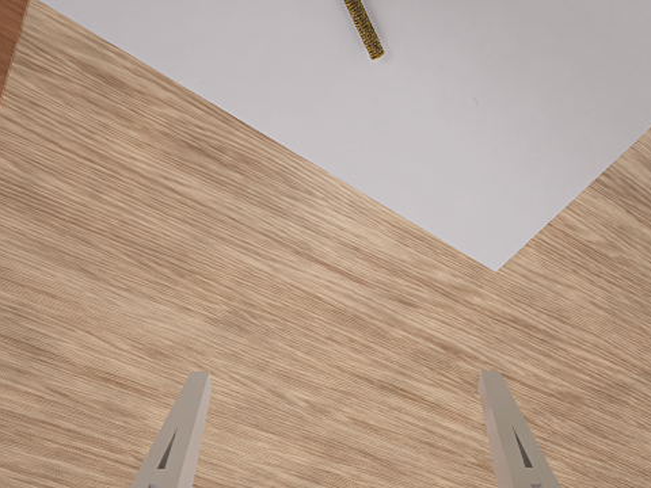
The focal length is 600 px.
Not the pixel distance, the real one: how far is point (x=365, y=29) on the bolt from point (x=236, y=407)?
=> 15.5 in
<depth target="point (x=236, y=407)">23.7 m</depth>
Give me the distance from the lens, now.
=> It looks closer to 23.7 in, so I'd double-check that 23.7 m.
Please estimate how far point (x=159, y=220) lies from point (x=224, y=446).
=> 11.4 in
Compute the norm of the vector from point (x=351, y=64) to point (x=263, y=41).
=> 2.3 in
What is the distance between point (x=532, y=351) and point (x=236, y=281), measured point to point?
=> 10.9 in
